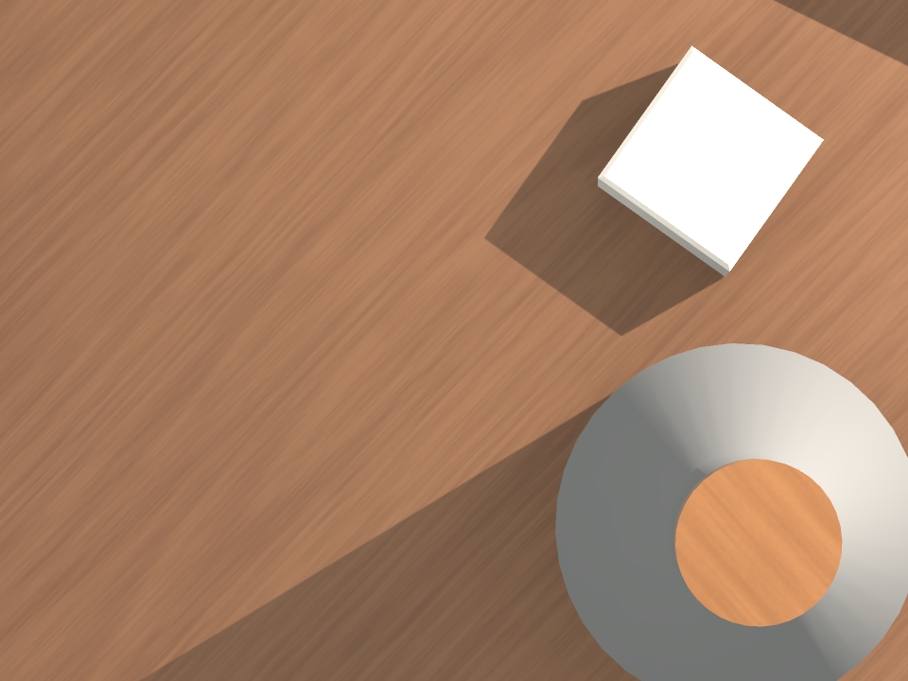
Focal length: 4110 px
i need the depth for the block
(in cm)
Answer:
about 100.1 centimeters
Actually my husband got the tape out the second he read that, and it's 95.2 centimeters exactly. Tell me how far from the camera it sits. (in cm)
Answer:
95.2 centimeters
